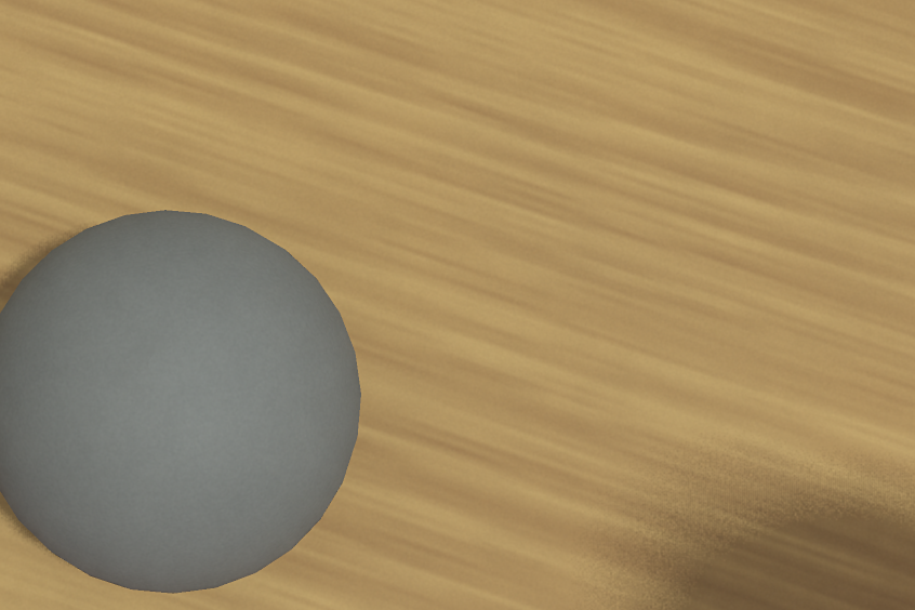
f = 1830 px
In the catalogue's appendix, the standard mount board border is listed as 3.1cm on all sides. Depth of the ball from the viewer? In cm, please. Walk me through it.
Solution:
Real size ≈ 6.4 cm
Endpoints: (7, 304), (331, 499)
Apparent size = √((331 − 7)² + (499 − 304)²) = 378 px
Distance = focal length × real size ÷ apparent size = 1830 × 6.4 ÷ 378 = 31.0 cm
